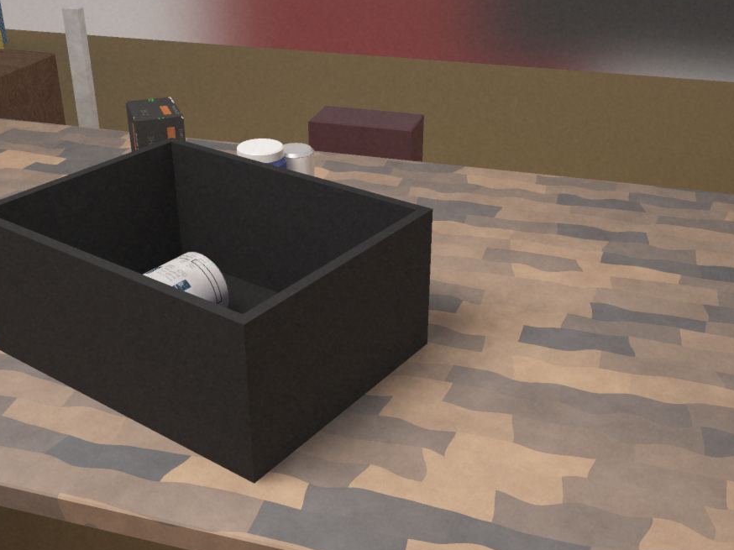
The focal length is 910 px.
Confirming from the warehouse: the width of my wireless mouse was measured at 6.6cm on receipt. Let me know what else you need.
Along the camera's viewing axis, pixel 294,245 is 110.4cm out.
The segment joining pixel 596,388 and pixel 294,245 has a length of 39.1cm.
